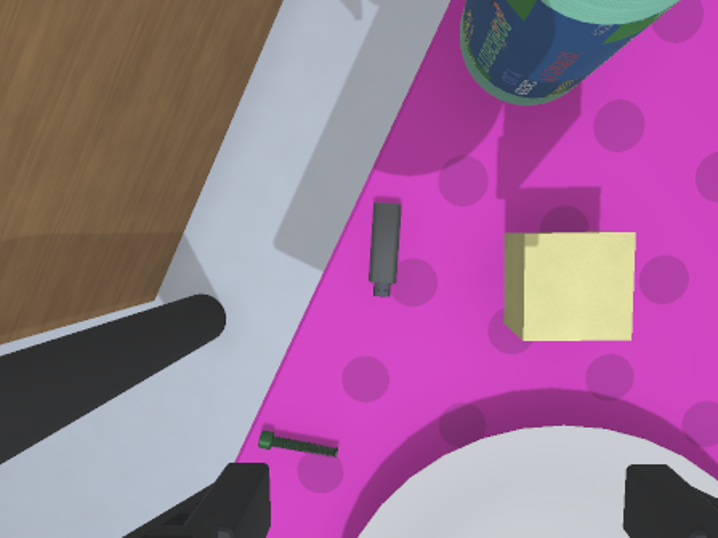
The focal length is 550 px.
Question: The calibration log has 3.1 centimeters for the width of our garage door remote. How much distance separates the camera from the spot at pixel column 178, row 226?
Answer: 97.5 centimeters

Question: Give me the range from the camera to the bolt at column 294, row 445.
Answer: 27.7 centimeters

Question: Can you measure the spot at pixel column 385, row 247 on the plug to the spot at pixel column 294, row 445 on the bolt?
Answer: 11.2 centimeters

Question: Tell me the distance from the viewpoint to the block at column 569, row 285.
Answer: 22.3 centimeters

